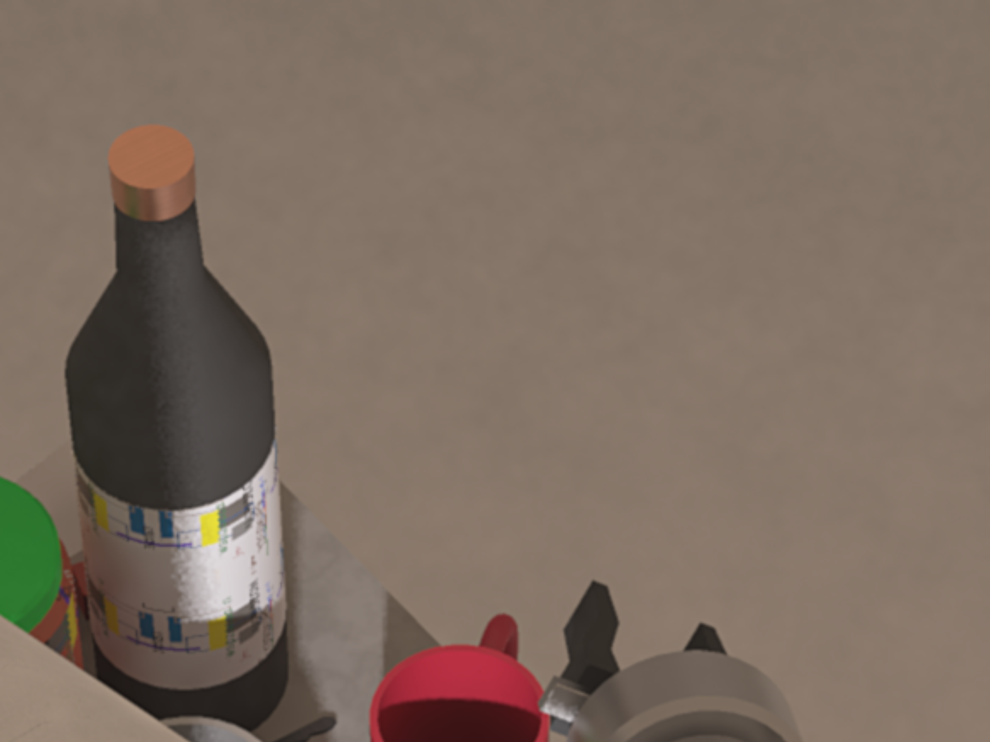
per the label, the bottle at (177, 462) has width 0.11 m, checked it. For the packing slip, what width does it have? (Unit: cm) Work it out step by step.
Actual size = 11.0 cm (your figure)
There's nothing to calculate: the width is 11.0 cm.
